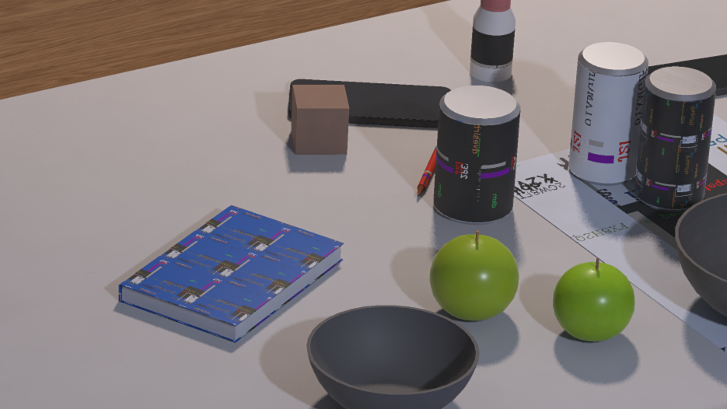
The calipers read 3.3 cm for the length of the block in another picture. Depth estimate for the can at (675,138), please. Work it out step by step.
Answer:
Real size ~ 13.4 cm
Opposite edges: (667, 211), (682, 67)
Size in pixels = sqrt((682 - 667)**2 + (211 - 67)**2) = 145 px
Focal length ~ 3340 px
Distance = focal length * real size / size in pixels = 3340 * 13.4 / 145 = 308.7 cm
